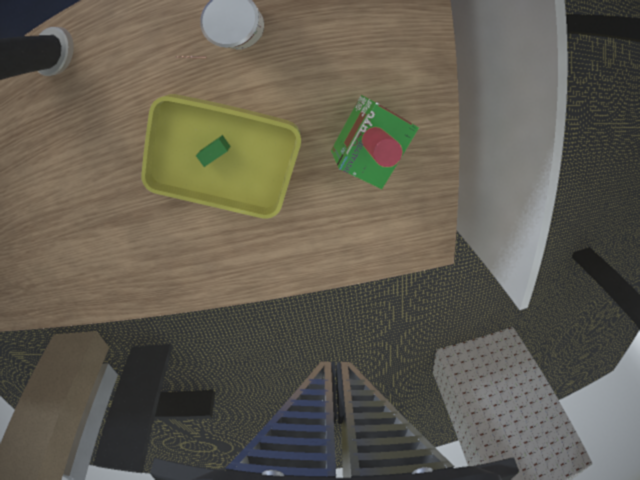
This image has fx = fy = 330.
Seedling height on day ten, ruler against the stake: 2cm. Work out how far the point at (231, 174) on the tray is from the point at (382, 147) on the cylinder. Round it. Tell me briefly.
Looks like 28cm.
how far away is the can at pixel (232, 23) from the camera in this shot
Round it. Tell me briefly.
It's about 33cm away.
